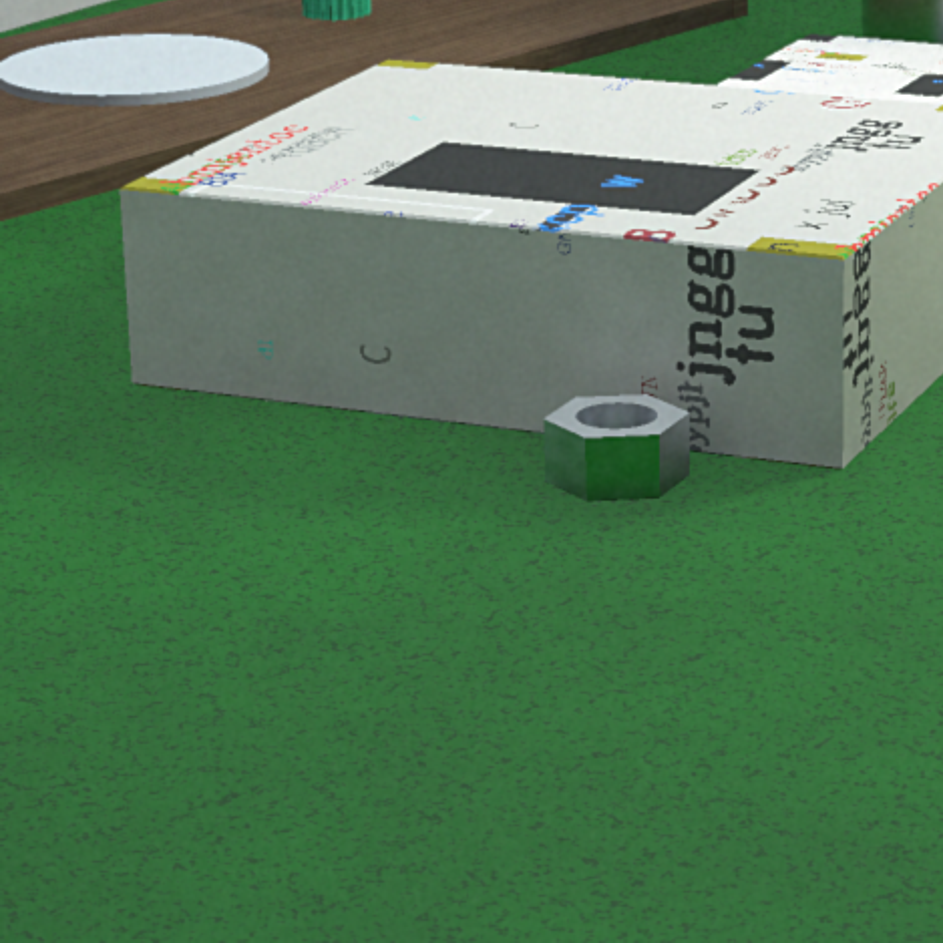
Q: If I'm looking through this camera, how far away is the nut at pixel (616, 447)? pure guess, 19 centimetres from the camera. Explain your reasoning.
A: Physical size ≈ 3.6 cm
Opposite edges: (545, 447), (688, 447)
Apparent size = 688 - 545 = 143 px
Focal length ≈ 3530 px
Depth = focal length · physical size / apparent size = 3530 · 3.6 / 143 = 88.9 cm
